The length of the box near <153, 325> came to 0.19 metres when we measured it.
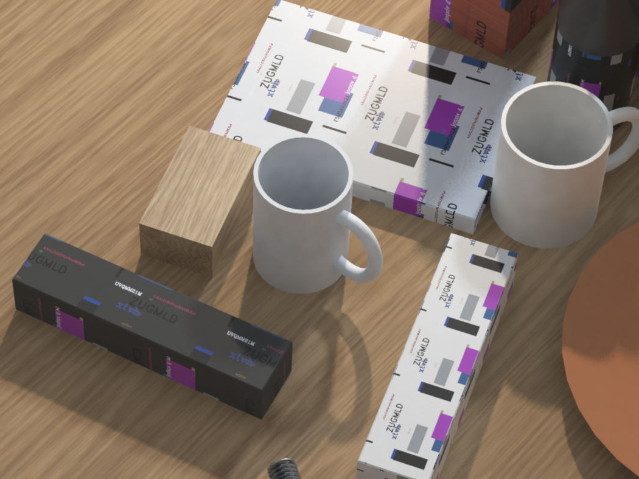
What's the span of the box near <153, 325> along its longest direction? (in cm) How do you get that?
True size = 19.0 cm, as given
No estimate is needed, so the answer is 19.0 cm.
